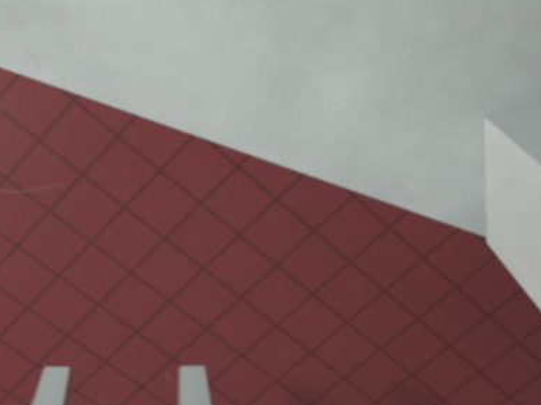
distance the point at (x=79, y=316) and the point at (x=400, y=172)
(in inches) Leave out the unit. 5
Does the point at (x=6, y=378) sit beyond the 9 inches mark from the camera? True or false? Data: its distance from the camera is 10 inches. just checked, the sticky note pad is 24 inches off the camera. True
